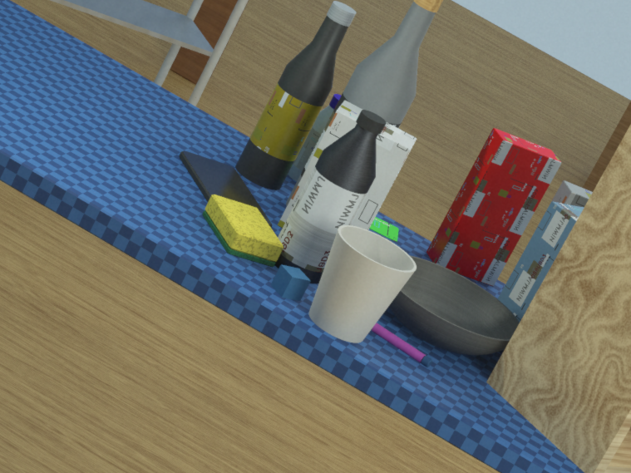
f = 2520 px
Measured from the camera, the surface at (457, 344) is 2.71 m away.
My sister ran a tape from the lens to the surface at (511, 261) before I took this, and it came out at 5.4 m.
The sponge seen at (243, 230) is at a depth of 2.73 m.
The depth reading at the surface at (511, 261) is 5.4 m.
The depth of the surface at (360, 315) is 2.64 m.
